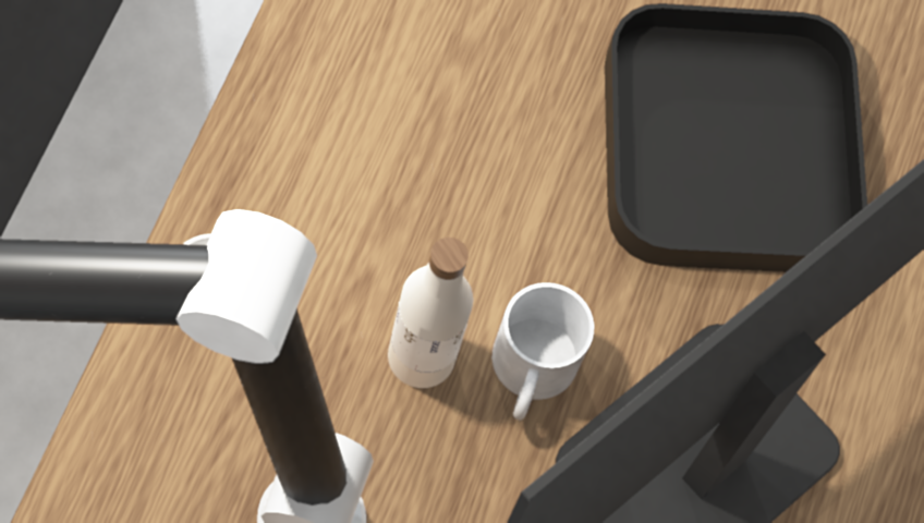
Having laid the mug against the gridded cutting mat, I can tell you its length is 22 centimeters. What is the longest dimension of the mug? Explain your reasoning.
True size ≈ 22.0 cm (given)
So the length is 22.0 cm.
